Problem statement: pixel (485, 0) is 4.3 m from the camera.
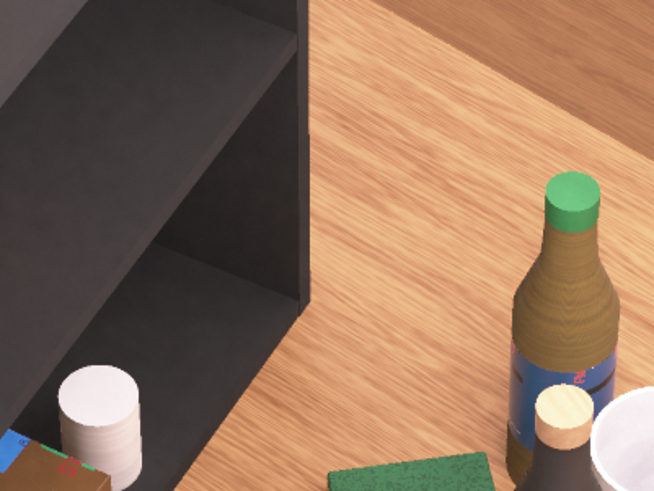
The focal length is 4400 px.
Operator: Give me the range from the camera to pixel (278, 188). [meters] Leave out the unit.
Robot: 2.8
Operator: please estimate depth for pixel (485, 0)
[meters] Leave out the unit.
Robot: 4.3
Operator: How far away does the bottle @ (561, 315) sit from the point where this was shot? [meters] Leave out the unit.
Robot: 2.7
